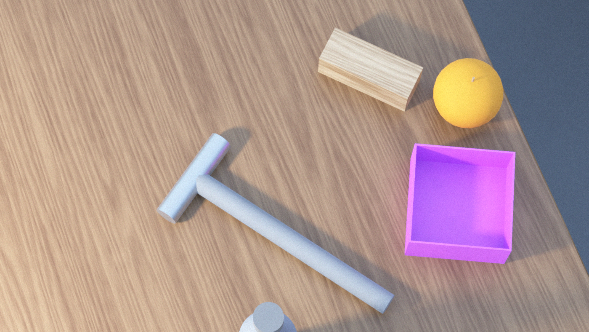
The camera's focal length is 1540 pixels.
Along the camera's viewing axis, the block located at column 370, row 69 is 177 cm out.
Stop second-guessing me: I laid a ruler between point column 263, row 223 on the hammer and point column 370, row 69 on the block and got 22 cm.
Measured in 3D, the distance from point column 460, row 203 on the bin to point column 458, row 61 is 16 cm.
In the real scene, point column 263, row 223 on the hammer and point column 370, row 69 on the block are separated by 22 cm, point to point.
